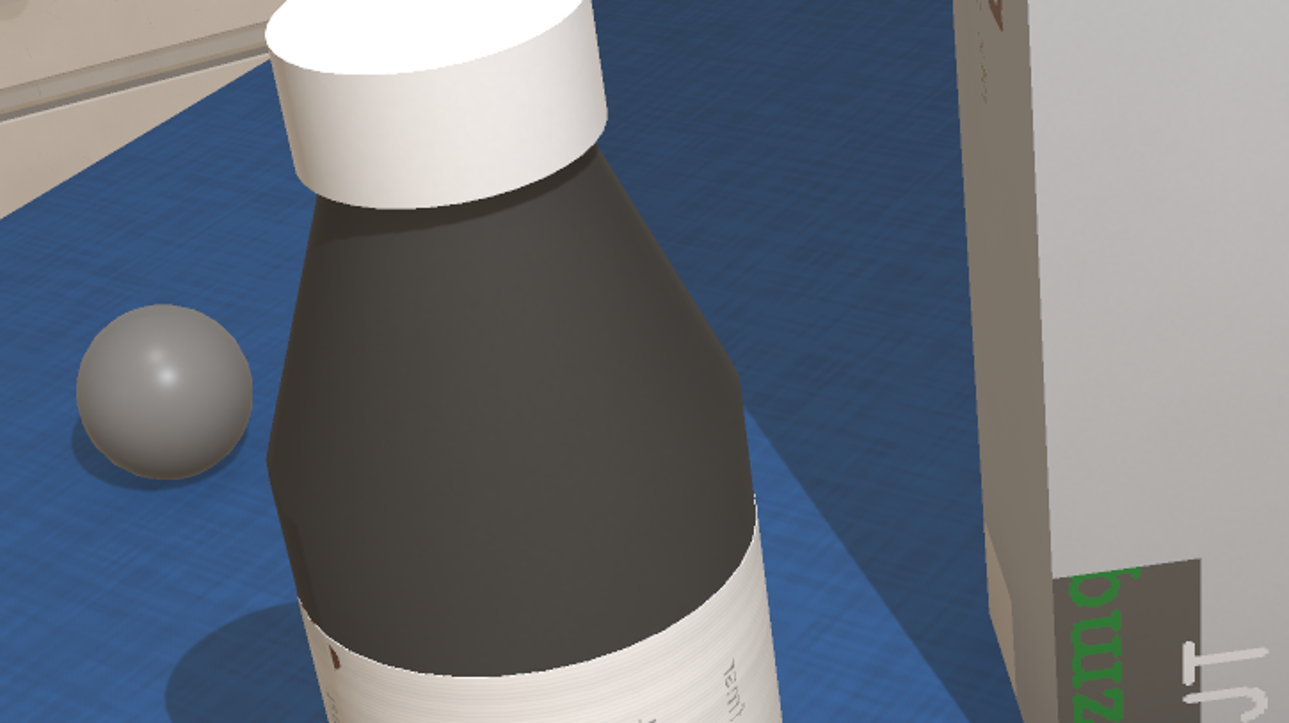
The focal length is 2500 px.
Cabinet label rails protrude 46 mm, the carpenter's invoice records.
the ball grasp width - 30 mm.
